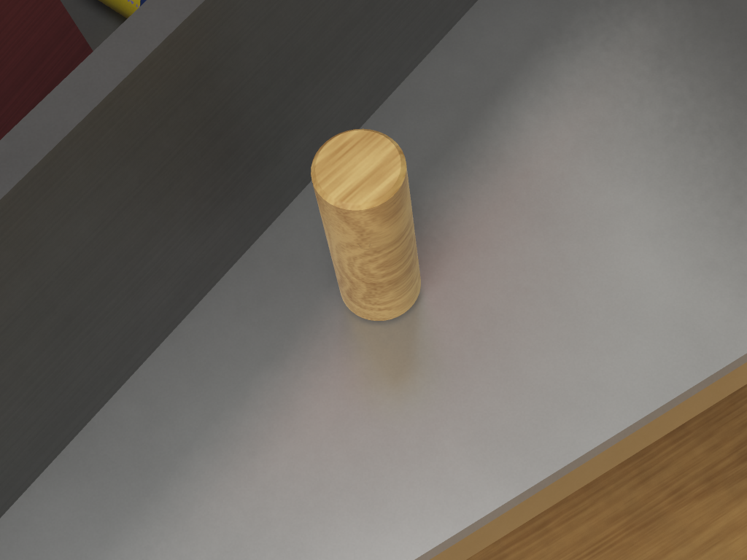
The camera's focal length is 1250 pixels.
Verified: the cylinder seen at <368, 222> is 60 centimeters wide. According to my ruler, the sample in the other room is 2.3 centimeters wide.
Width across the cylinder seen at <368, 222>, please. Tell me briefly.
I think there's been a mix-up: it looks like 2.7 centimeters, not 60 centimeters.

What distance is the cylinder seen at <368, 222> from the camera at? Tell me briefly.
36.4 centimeters, roughly.

